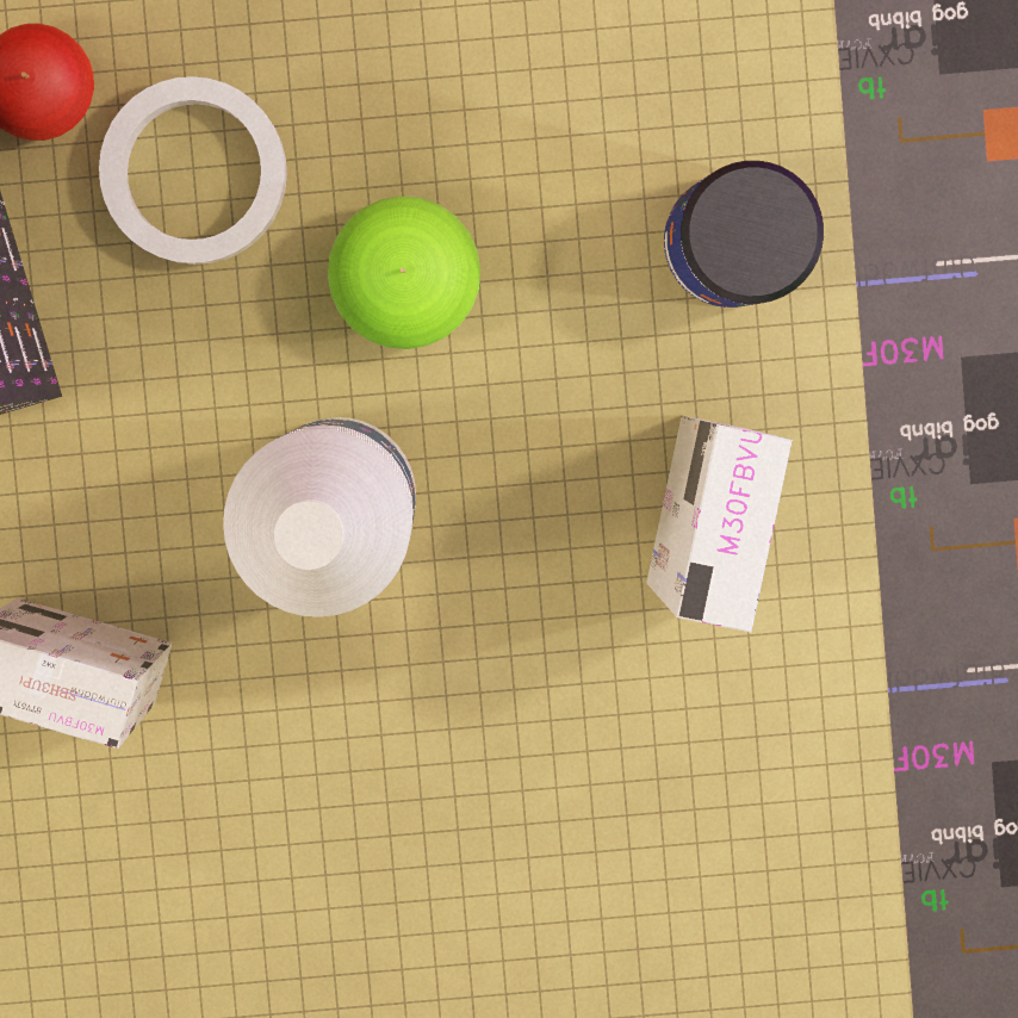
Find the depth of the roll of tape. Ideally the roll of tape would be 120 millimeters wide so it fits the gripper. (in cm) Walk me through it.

Physical span ≈ 10.2 cm
Opposite edges: (126, 104), (259, 237)
Span in the image = √((259 - 126)² + (237 - 104)²) = 188 px
Focal length ≈ 2550 px
Depth = focal length × physical span / span in the image = 2550 × 10.2 / 188 = 138.4 cm
